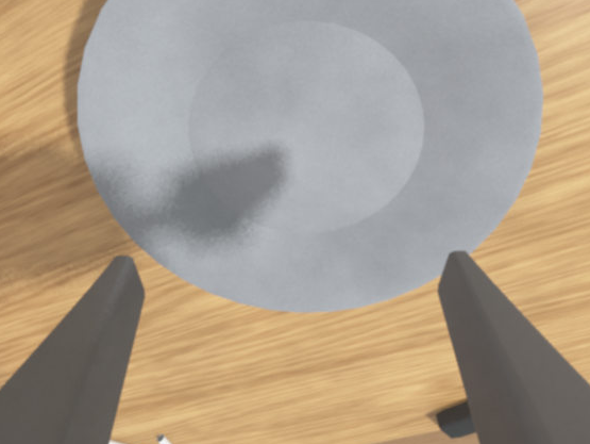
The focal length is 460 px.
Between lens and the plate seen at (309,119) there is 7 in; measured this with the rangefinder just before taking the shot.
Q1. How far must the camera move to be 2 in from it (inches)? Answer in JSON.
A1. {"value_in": 5}

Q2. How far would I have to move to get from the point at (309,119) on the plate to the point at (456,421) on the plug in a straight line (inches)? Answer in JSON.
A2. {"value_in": 9}

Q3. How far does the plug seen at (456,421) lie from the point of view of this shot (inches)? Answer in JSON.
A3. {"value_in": 12}

